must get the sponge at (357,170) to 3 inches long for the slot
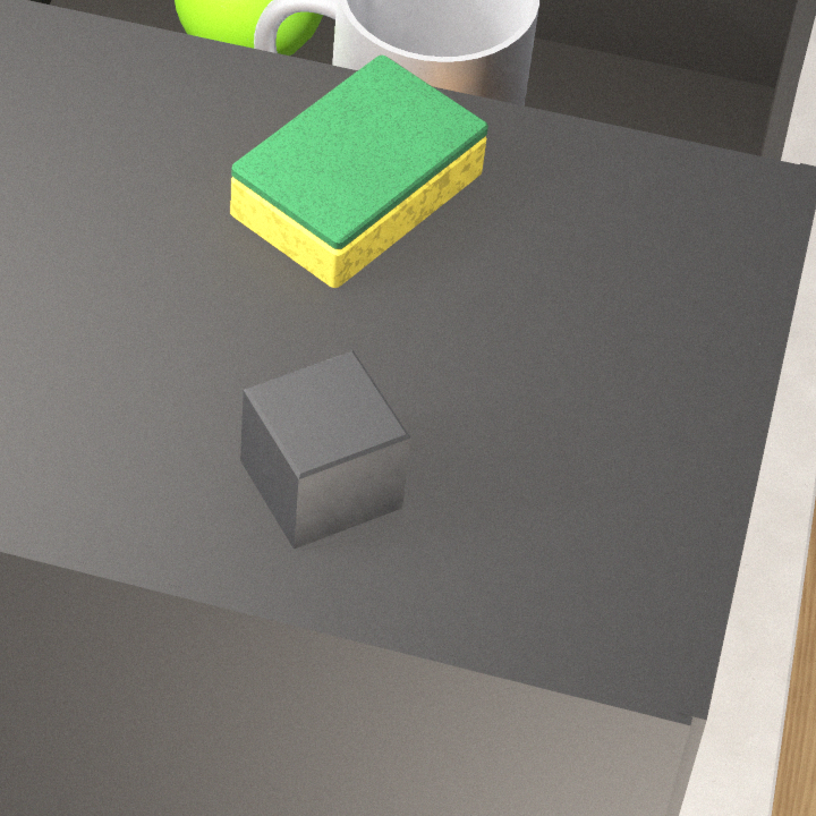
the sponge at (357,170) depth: 41.6 inches.
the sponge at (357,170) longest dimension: 3.6 inches.
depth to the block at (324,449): 37.6 inches.
